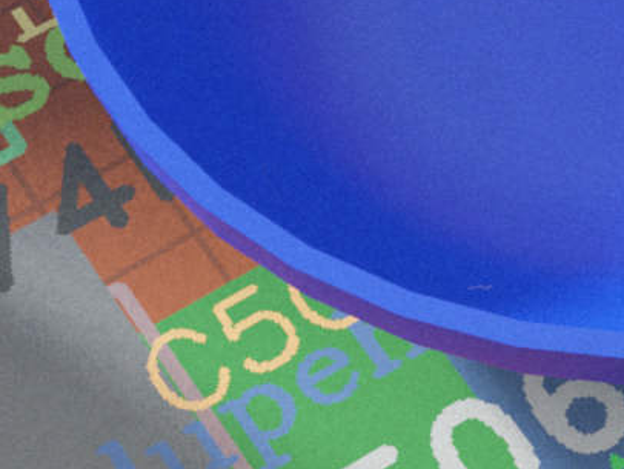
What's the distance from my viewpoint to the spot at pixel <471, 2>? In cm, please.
33.9
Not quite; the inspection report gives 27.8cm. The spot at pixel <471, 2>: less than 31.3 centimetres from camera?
yes
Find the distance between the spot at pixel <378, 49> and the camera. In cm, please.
27.5
